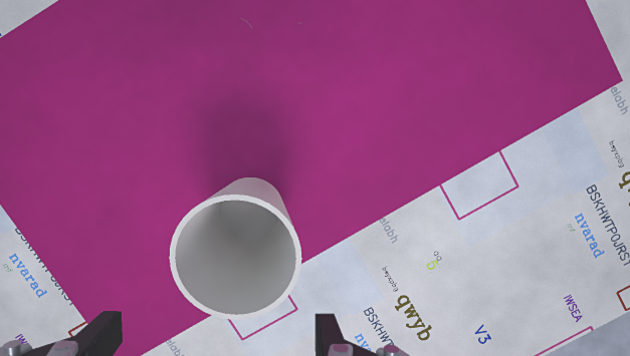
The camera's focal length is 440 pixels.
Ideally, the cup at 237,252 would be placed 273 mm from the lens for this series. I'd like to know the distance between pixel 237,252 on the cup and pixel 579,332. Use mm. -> about 281 mm
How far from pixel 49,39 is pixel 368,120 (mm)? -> about 234 mm
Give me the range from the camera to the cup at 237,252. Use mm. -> about 310 mm
